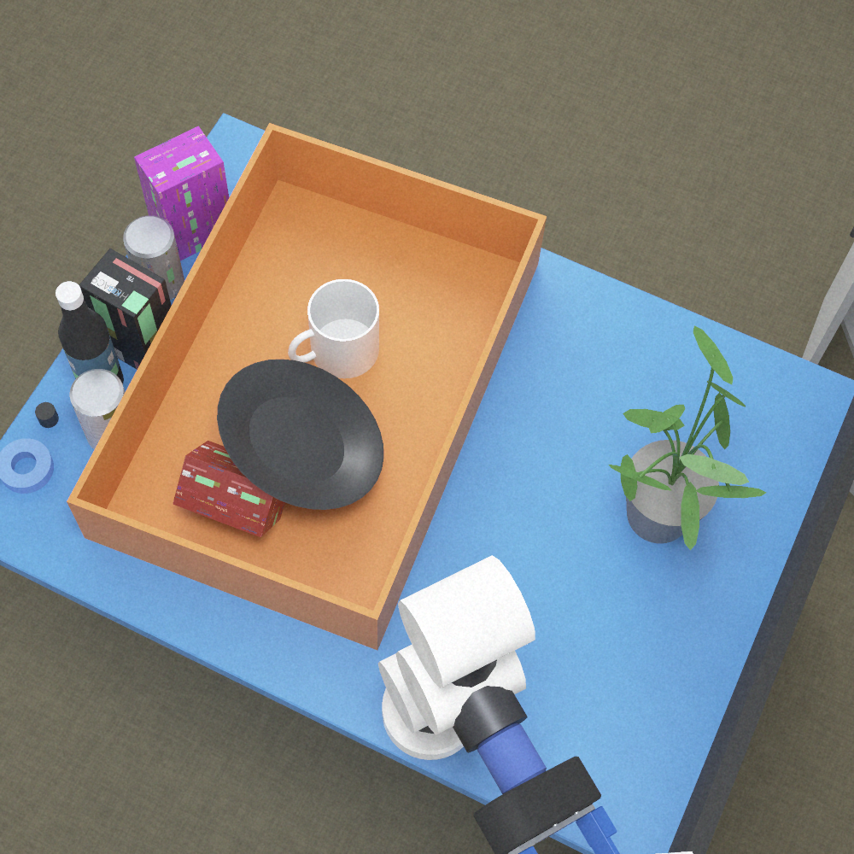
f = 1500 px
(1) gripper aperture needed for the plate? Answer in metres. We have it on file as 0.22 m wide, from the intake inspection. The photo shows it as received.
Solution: 0.22 m
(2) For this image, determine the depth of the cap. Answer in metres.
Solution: Approx. 1.92 m
